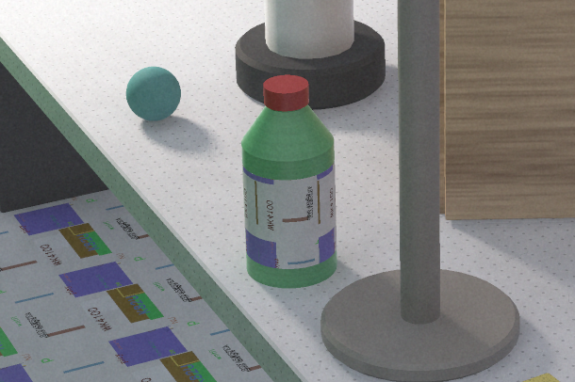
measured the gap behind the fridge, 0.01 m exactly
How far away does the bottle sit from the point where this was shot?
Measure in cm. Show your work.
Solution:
Physical size ≈ 14.5 cm
Endpoints: (285, 75), (291, 287)
Size in pixels = √((291 − 285)² + (287 − 75)²) = 212 px
Focal length ≈ 2220 px
Distance from the camera = focal length × physical size / size in pixels = 2220 × 14.5 / 212 = 151.8 cm
